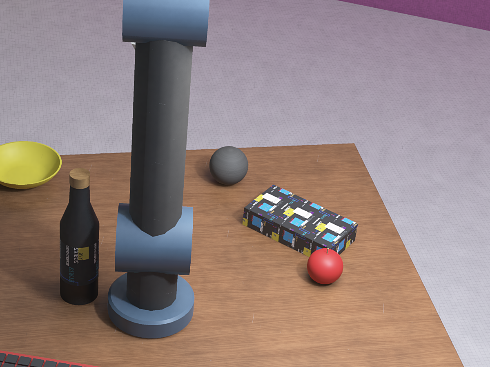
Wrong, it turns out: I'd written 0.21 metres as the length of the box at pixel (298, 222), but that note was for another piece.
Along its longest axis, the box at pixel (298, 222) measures 0.18 metres.
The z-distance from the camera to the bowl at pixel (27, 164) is 2.13 metres.
